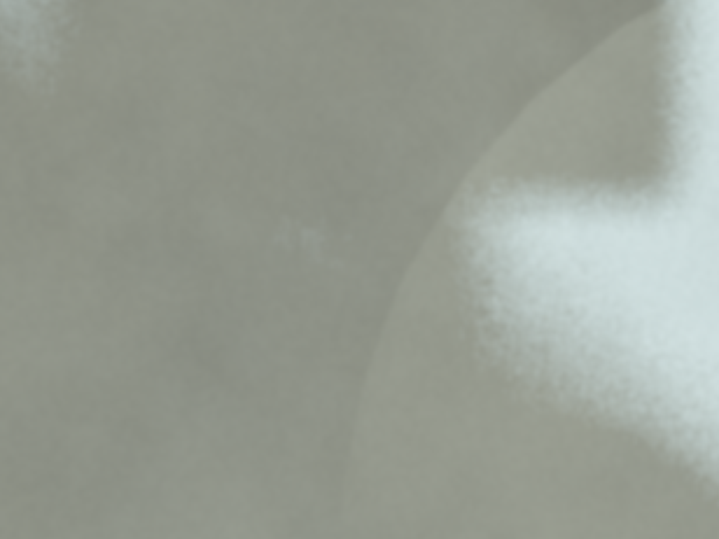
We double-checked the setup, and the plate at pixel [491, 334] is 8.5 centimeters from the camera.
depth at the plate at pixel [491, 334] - 8.5 centimeters
